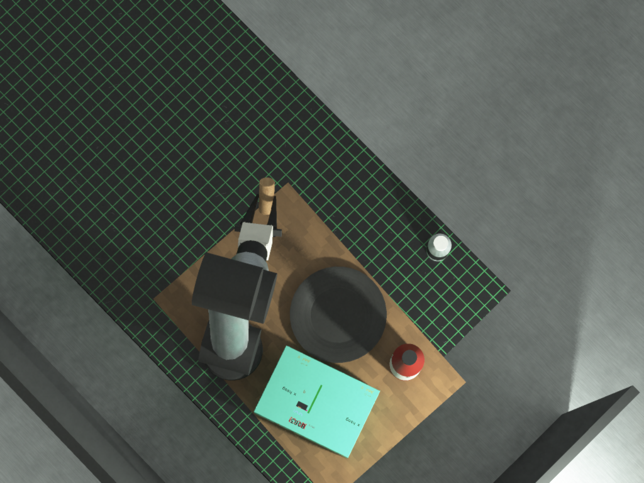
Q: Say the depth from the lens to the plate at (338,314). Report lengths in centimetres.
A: 395cm
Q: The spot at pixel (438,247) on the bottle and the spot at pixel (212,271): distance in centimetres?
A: 70cm
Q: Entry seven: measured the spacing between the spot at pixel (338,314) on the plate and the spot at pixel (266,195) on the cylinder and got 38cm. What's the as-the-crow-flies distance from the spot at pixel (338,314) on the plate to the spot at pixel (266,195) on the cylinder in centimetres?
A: 38cm
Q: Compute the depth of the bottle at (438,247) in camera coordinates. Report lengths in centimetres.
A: 389cm
